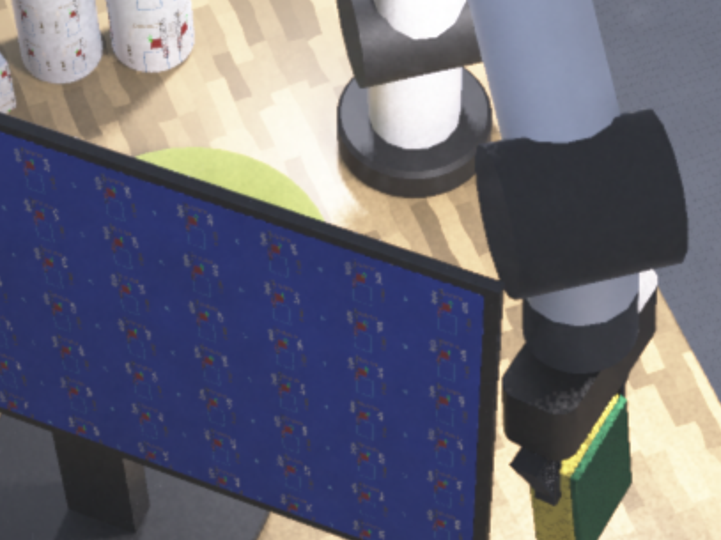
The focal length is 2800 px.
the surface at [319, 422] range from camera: 176 cm
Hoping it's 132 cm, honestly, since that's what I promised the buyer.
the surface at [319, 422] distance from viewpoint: 176 cm
